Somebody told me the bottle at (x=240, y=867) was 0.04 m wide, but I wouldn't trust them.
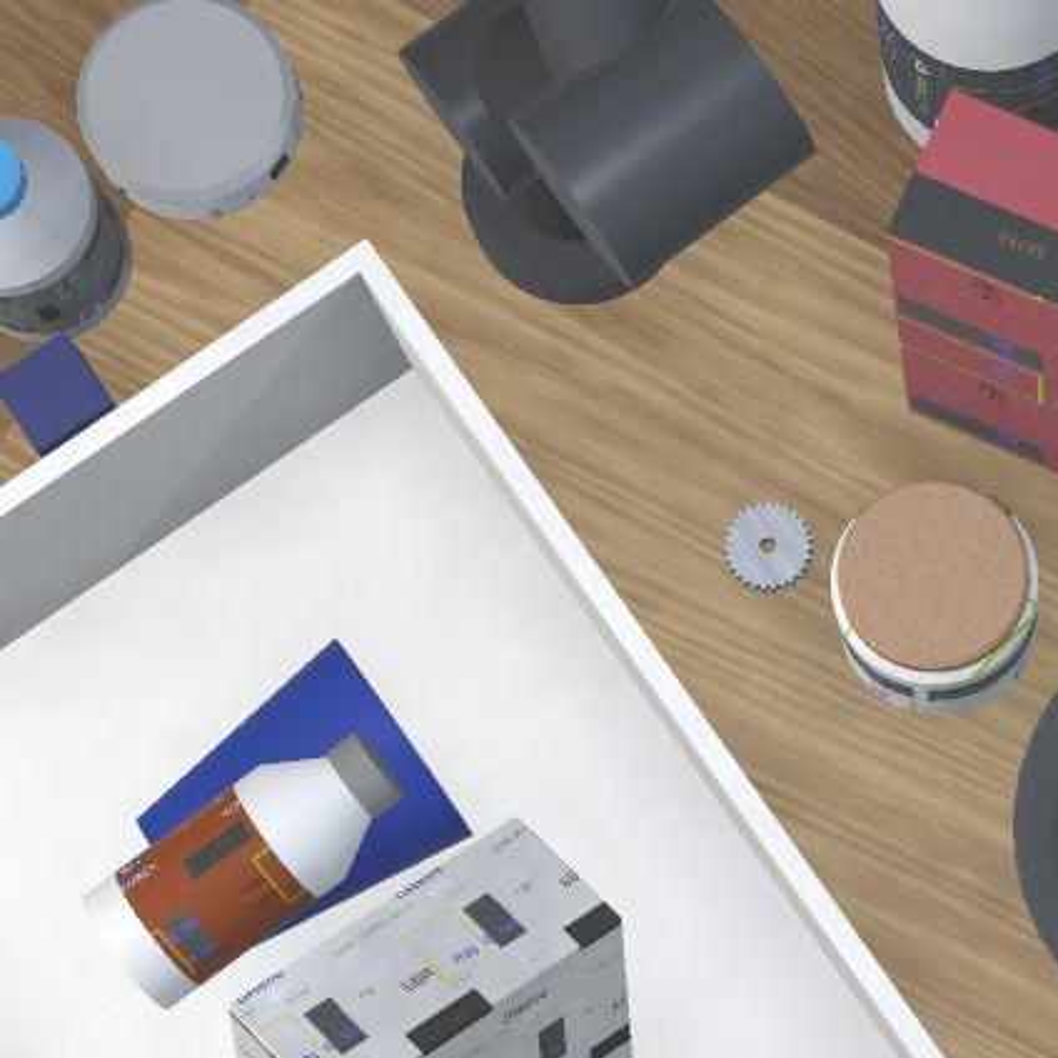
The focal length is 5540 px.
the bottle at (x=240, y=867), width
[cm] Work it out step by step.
Distance from the camera ~ 201.0 cm
Endpoints: (209, 805), (292, 917)
Span in pixels = sqrt((292 - 209)**2 + (917 - 805)**2) = 139 px
Actual span = distance from the camera * span in pixels / focal length = 201.0 * 139 / 5540 = 5.0 cm
